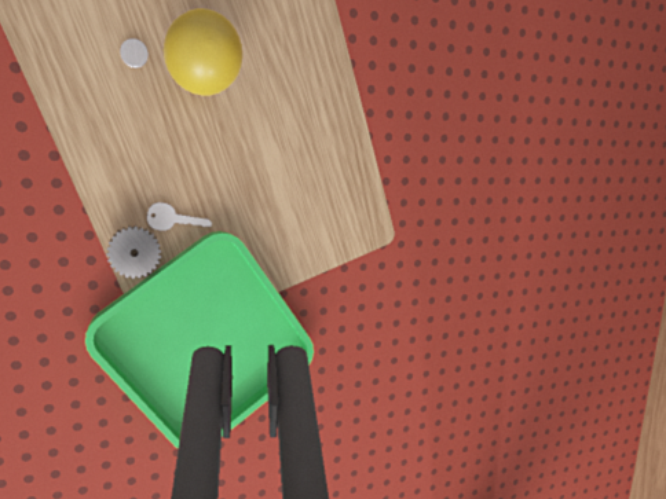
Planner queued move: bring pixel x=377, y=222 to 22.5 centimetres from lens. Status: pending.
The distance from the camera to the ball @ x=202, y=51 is 27.1 centimetres.
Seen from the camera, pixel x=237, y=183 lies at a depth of 35.1 centimetres.
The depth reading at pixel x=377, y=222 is 41.8 centimetres.
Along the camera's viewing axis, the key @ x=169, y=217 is 32.7 centimetres out.
